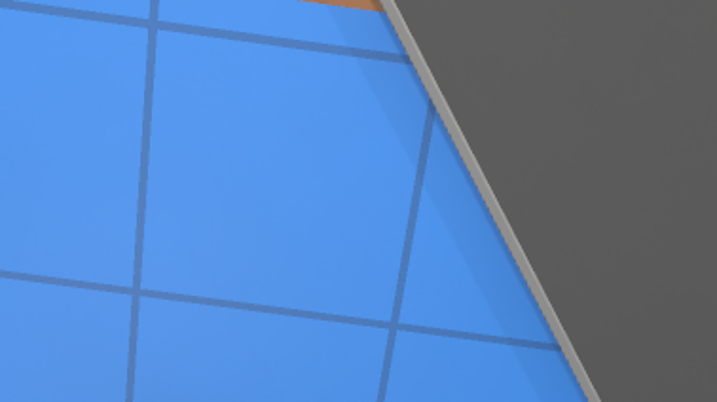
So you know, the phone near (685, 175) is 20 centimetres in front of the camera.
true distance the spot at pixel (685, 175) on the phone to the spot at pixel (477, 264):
5.9 centimetres.
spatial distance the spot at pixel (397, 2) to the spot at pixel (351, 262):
7.3 centimetres.
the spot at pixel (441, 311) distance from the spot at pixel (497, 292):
1.7 centimetres.
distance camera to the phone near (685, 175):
20 centimetres.
